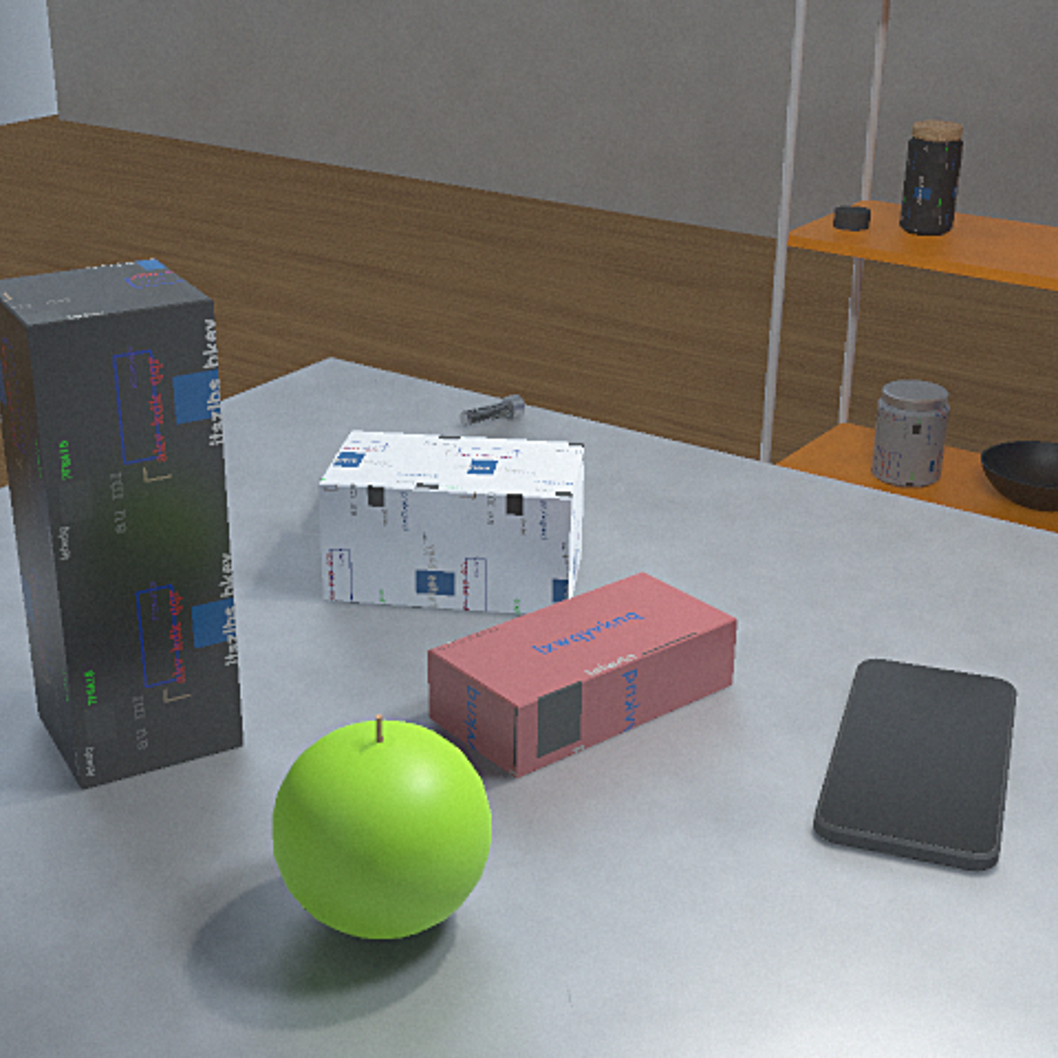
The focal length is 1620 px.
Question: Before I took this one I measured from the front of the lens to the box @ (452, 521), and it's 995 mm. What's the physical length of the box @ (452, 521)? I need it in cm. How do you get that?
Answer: Distance from the camera ≈ 99.5 cm (as stated)
Edges: (321, 516), (580, 530)
Apparent size = sqrt((580 - 321)^2 + (530 - 516)^2) = 259 px
Actual size = distance from the camera * apparent size / focal length = 99.5 * 259 / 1620 = 15.9 cm
